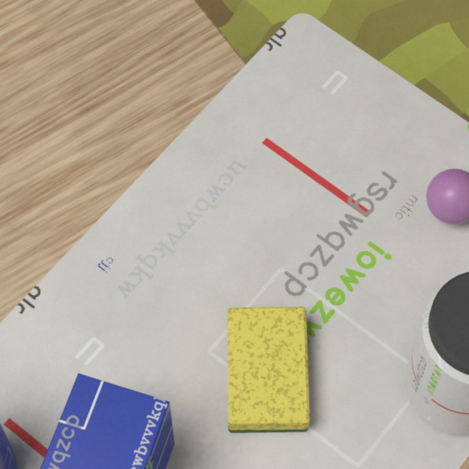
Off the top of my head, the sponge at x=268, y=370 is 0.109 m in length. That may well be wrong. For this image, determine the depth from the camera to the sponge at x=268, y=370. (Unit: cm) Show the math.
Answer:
Physical size ≈ 9.1 cm
Edge pixels: (267, 307), (269, 432)
Size in pixels = sqrt((269 - 267)^2 + (432 - 307)^2) = 125 px
Focal length ≈ 1430 px
Distance from the camera = focal length * physical size / size in pixels = 1430 * 9.1 / 125 = 104.1 cm
